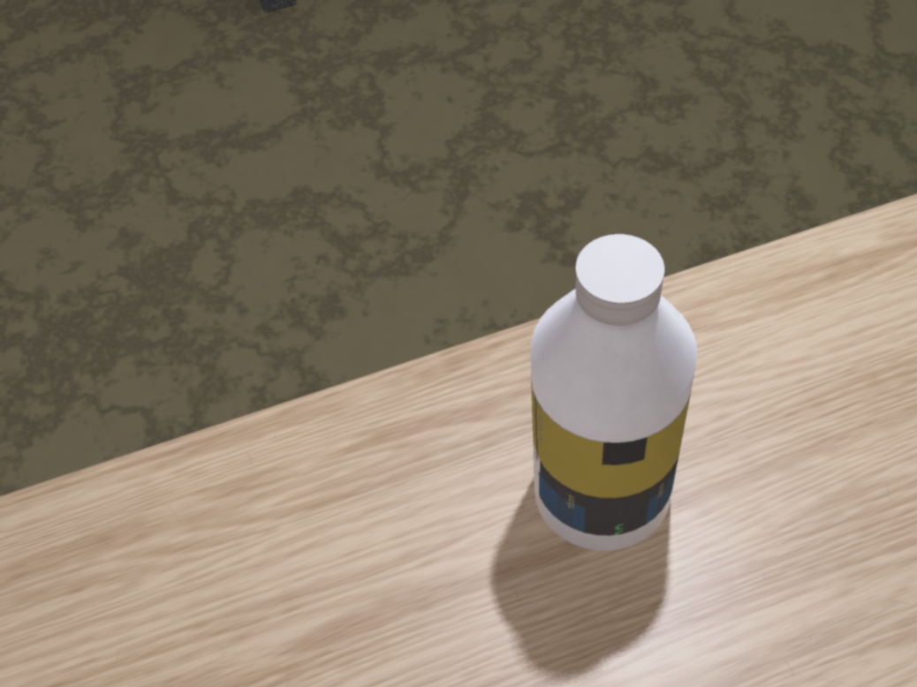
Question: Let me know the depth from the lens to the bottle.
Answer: Relative to the camera, the bottle sits at a depth of 39.3 centimeters.

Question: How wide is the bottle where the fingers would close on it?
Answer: The bottle has a width of 6 centimeters.

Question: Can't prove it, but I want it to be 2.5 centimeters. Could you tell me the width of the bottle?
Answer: Measured across, the bottle comes to 6 centimeters.

